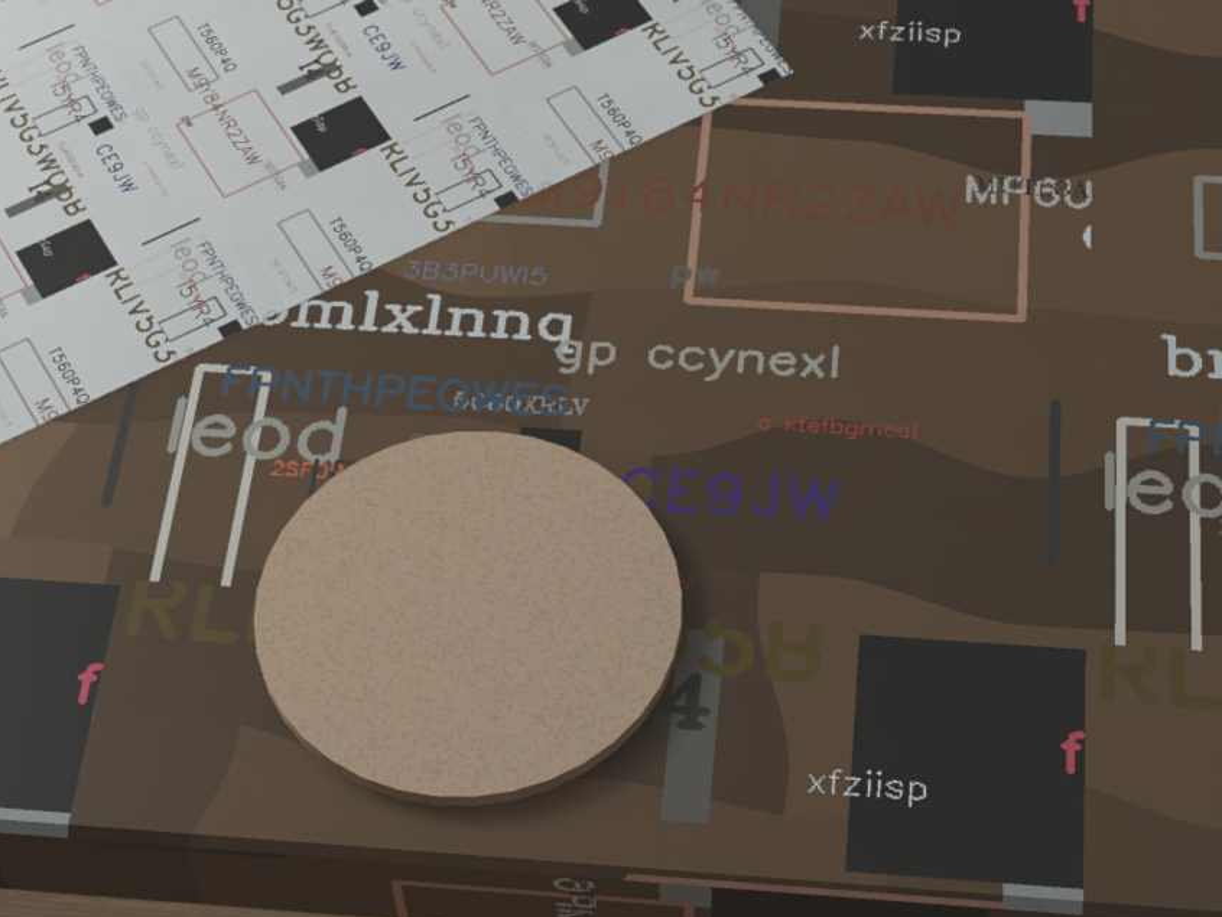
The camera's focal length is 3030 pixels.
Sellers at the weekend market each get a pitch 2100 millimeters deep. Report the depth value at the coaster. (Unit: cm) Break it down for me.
True span ≈ 8.8 cm
Edges: (254, 618), (681, 618)
Apparent span = 681 - 254 = 427 px
Depth = focal length × true span / apparent span = 3030 × 8.8 / 427 = 62.4 cm
